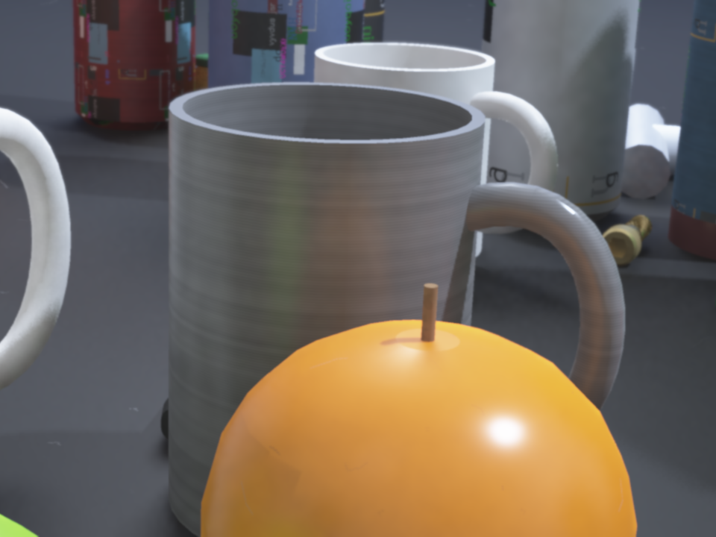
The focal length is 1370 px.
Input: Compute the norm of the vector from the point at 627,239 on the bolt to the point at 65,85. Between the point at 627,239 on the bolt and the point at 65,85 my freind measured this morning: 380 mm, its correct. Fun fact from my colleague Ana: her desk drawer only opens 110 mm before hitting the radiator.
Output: 380 mm
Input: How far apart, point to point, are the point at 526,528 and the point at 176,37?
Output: 467 mm
